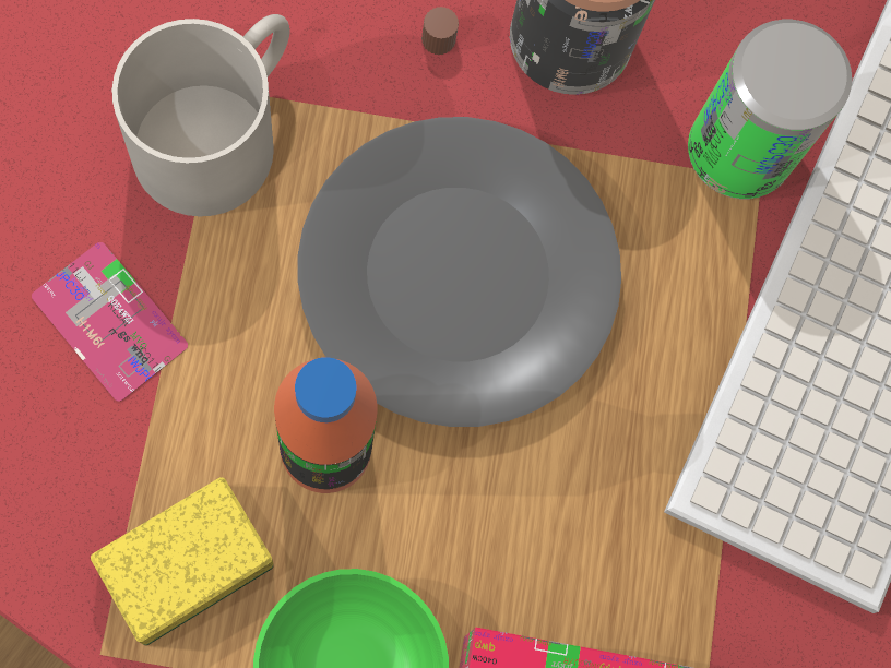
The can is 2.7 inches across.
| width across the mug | 3.8 inches |
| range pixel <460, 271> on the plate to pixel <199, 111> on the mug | 7.9 inches |
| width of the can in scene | 2.7 inches |
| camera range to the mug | 41.2 inches |
